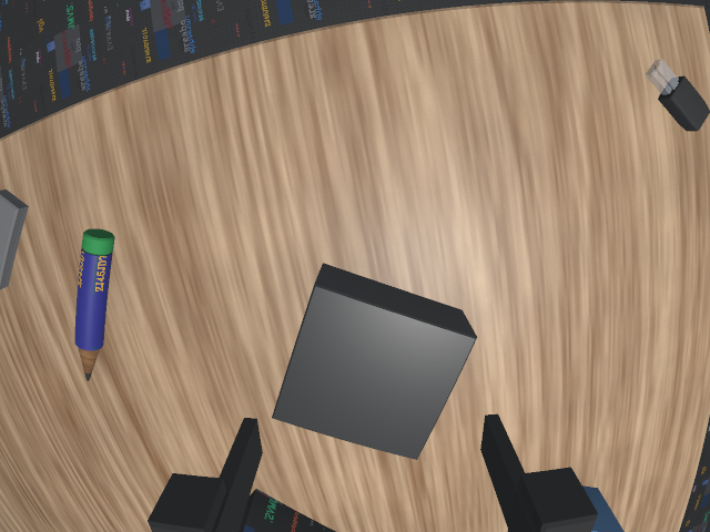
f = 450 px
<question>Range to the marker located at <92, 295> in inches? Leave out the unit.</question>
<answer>8.3</answer>
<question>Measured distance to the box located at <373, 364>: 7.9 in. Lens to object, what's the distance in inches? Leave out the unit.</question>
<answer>7.9</answer>
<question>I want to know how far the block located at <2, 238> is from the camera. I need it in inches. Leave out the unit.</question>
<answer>8.6</answer>
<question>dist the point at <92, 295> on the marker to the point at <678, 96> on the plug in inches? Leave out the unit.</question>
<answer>13</answer>
